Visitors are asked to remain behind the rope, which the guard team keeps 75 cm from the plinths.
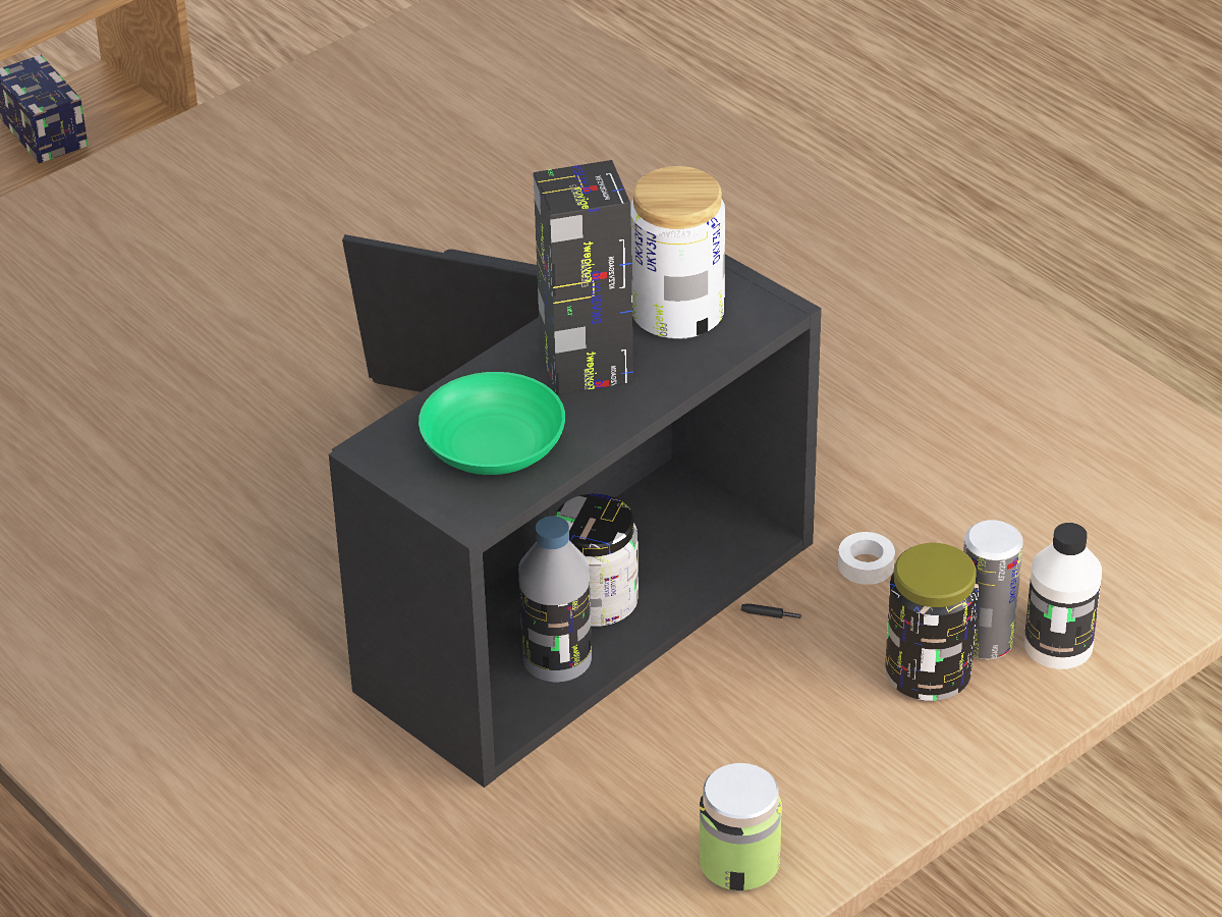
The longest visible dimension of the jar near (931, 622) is 15 cm.
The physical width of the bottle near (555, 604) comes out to 6 cm.
